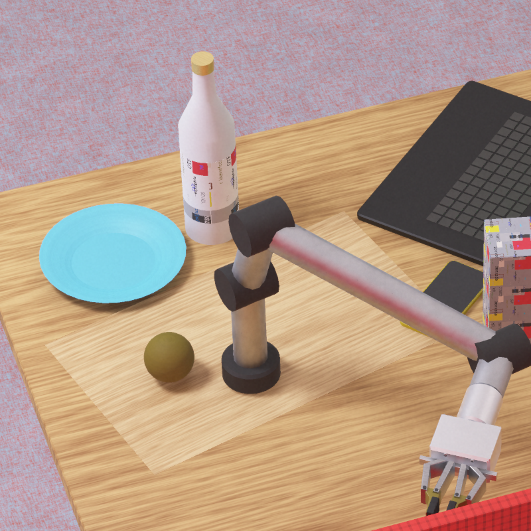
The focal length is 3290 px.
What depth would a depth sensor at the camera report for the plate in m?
4.53
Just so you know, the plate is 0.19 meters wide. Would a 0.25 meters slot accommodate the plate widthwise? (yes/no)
yes
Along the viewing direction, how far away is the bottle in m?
4.22
